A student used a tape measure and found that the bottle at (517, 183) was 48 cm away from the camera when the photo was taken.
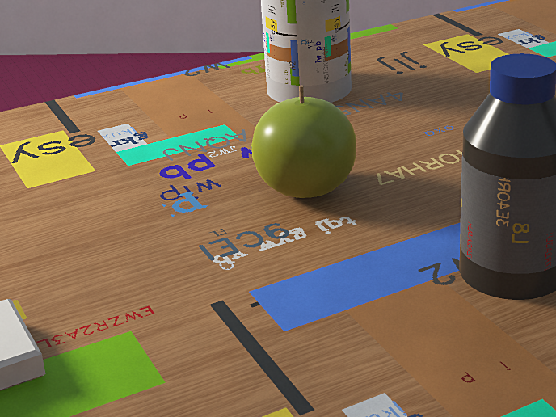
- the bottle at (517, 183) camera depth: 48 cm
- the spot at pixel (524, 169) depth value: 47.6 cm
